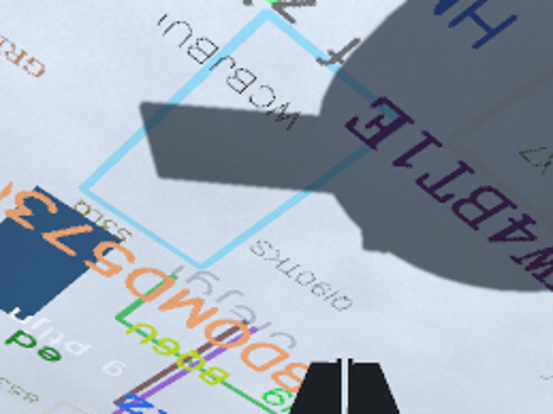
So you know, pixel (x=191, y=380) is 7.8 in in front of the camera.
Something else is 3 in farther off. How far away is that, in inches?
10.8 in
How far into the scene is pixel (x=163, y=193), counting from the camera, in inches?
~6 in
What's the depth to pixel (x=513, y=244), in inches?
~5.6 in
